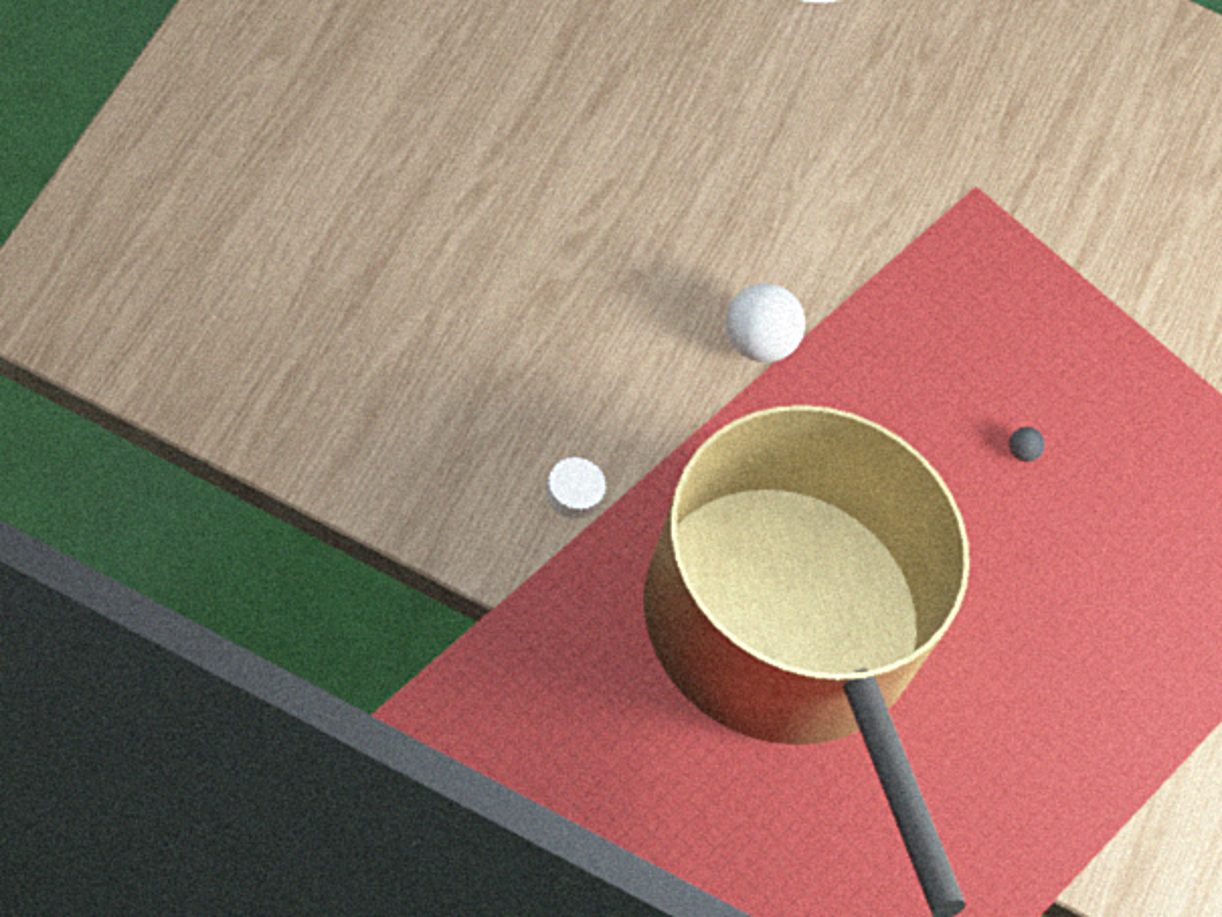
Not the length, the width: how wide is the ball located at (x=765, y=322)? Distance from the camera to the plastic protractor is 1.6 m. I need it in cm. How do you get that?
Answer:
Depth ≈ 221.3 cm
Endpoints: (727, 322), (802, 322)
Span in the image = 802 - 727 = 75 px
Focal length ≈ 3110 px
Actual span = depth * span in the image / focal length = 221.3 * 75 / 3110 = 5.3 cm
